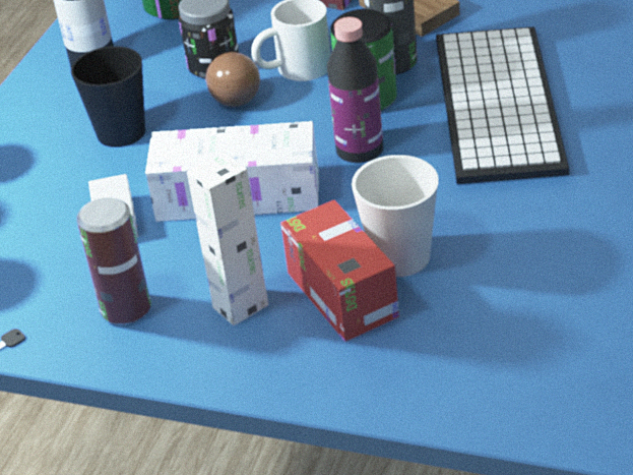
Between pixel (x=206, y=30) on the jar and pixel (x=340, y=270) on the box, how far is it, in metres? 0.5 m
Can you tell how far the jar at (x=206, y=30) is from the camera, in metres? 1.8 m
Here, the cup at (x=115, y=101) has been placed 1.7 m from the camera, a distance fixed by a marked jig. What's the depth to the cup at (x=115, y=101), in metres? 1.7 m
